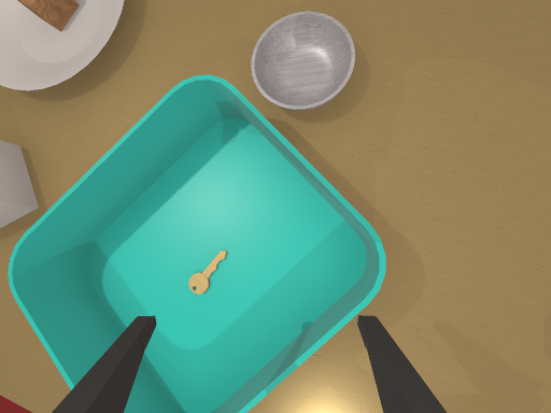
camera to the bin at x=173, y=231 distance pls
around 29.1 centimeters
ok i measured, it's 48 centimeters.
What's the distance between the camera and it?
48 centimeters
